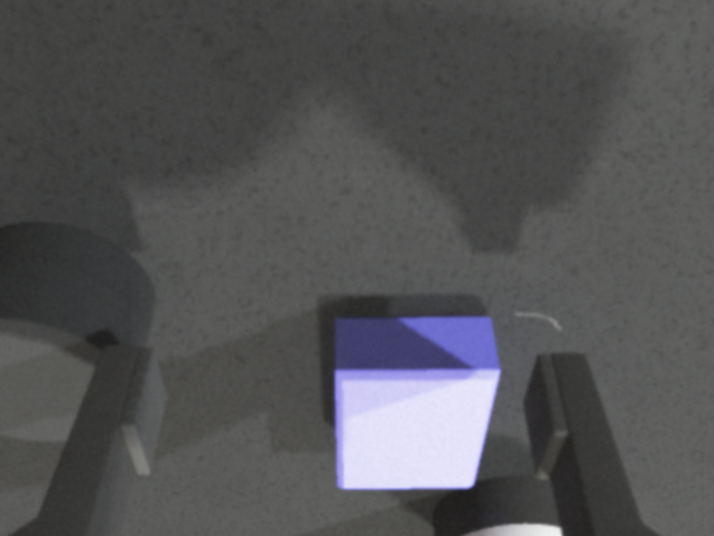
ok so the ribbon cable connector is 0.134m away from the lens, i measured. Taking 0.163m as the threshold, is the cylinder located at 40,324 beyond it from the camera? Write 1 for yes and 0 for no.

0

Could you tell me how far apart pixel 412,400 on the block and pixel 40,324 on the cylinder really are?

About 0.076m, straight-line.

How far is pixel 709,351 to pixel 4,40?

Just about 0.163m.

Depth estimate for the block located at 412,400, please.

0.162m, roughly.

